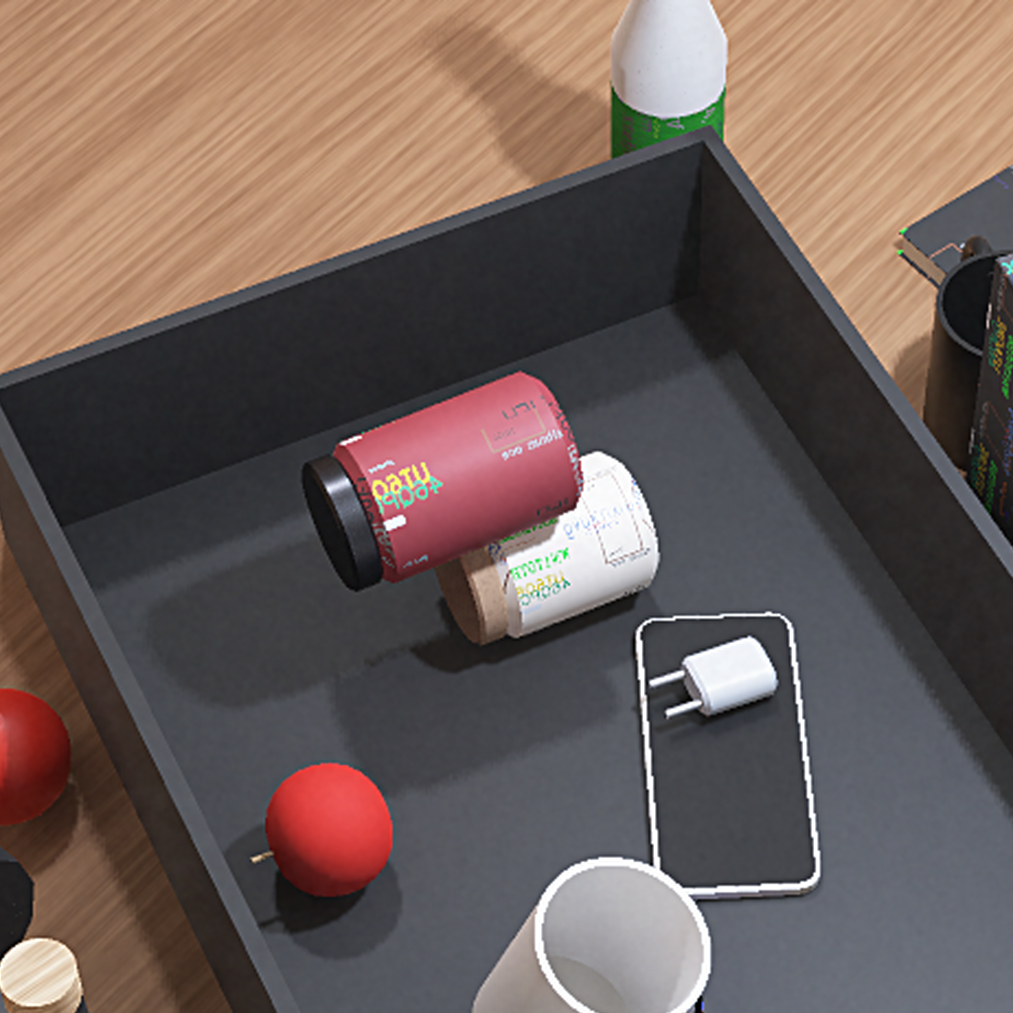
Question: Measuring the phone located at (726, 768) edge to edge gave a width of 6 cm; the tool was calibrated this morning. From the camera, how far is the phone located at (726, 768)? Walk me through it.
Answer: Actual span ≈ 6.0 cm, as given
Endpoints: (645, 763), (805, 750)
Apparent span = √((805 - 645)² + (763 - 750)²) = 161 px
Focal length ≈ 3370 px
Distance = focal length × actual span / apparent span = 3370 × 6.0 / 161 = 125.6 cm
